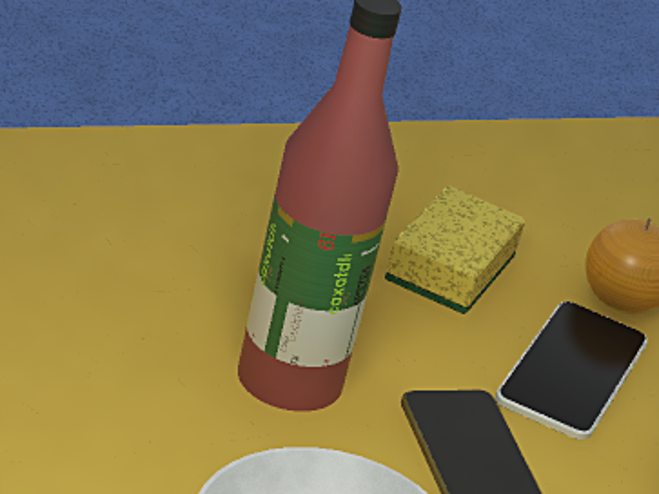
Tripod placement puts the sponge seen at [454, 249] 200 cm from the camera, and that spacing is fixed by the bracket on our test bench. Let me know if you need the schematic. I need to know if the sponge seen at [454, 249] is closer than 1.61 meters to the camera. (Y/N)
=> N
